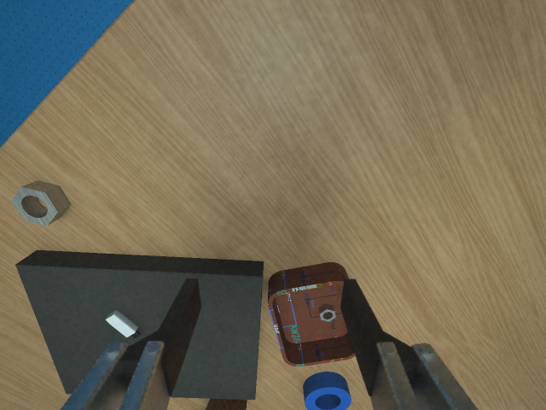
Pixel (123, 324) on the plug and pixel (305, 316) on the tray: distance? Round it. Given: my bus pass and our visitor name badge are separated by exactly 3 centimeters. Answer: 19 centimeters
